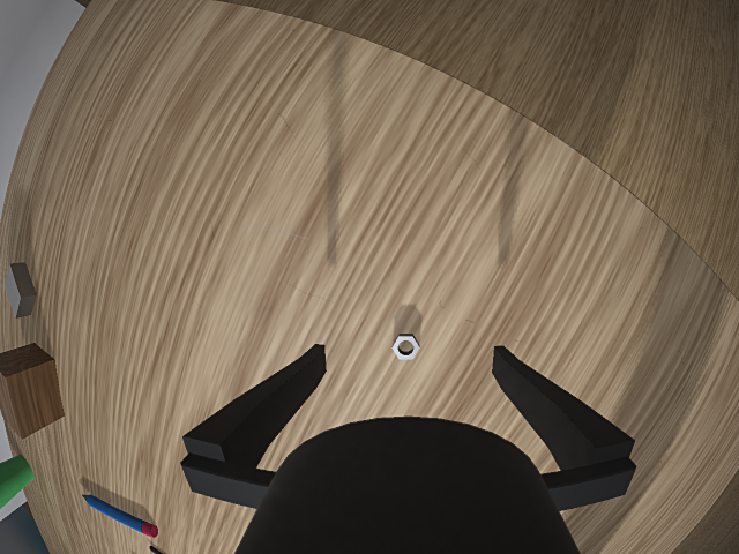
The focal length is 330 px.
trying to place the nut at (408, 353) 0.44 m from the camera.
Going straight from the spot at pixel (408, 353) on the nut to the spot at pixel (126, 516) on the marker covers 0.37 m.
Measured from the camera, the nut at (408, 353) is 0.17 m away.
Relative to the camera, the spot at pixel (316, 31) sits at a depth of 0.17 m.
